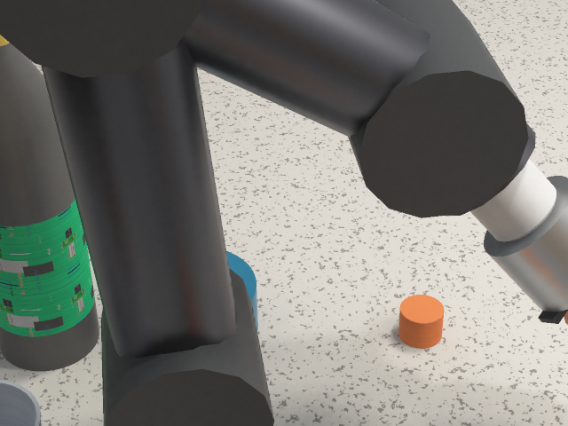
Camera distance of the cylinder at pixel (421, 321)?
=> 965 millimeters
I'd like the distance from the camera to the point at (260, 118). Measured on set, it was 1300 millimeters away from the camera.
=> 1300 millimeters
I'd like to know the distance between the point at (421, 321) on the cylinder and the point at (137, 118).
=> 434 millimeters
